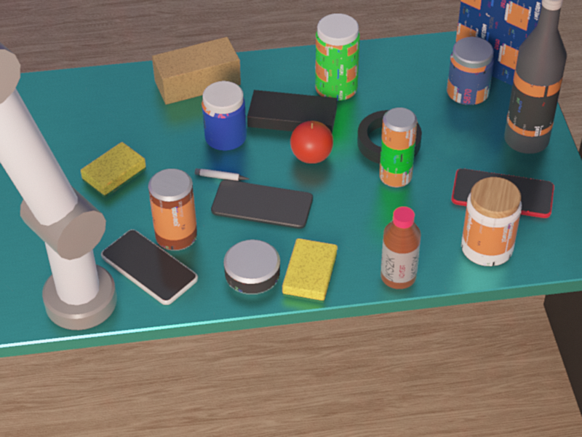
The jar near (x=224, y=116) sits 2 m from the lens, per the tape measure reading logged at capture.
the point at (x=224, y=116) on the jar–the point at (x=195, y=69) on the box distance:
0.15 m.
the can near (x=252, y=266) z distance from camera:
1.85 m.
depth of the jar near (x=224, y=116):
2 m.
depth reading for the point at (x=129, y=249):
1.91 m.
